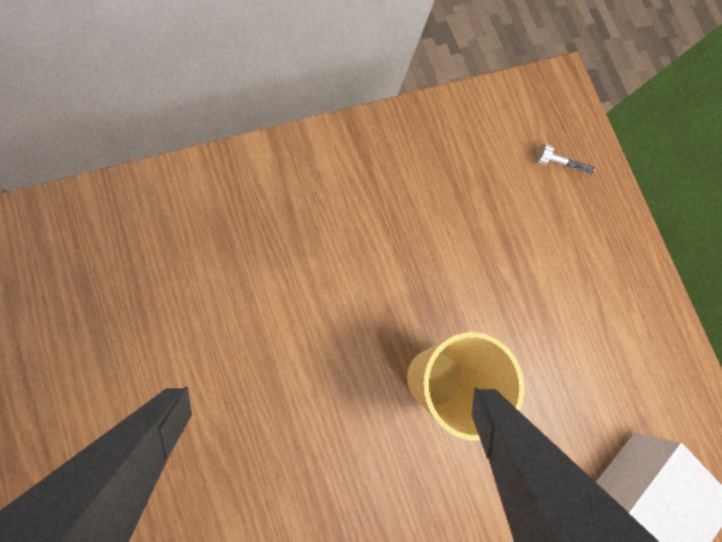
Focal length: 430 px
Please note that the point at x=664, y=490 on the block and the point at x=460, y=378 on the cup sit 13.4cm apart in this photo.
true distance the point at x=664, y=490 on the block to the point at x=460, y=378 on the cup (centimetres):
13.4
